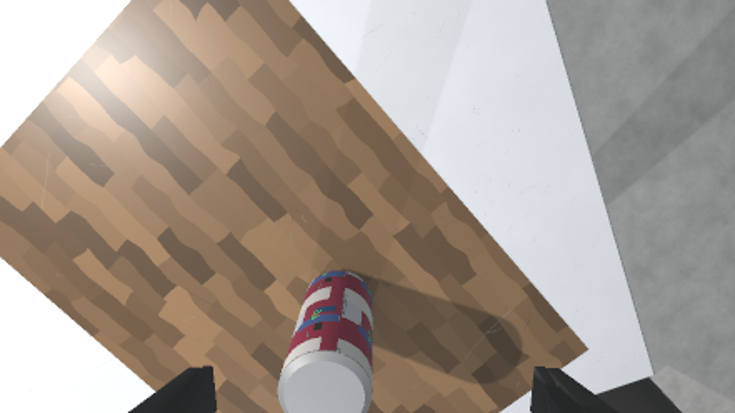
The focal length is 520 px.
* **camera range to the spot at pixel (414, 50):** 37 cm.
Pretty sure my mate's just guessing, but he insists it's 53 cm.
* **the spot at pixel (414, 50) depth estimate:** 37 cm.
